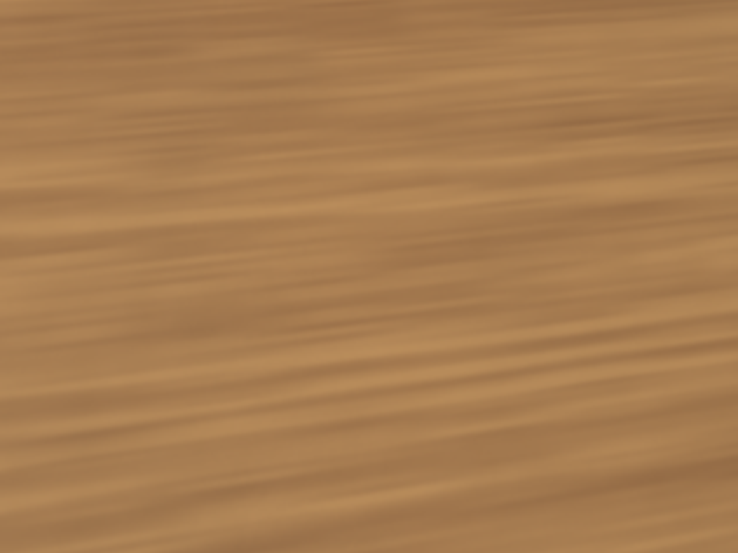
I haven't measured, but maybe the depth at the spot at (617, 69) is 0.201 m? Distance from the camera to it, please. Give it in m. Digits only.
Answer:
0.257
